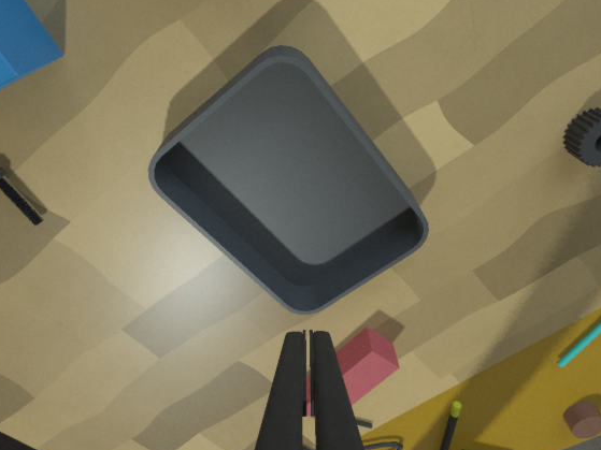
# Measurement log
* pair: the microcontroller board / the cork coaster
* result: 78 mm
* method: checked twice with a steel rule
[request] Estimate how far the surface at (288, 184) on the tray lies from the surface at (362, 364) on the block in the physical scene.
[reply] Approximately 138 mm
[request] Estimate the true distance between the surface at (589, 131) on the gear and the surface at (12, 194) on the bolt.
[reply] Approximately 313 mm
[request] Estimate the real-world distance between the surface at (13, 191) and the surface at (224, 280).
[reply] Approximately 129 mm
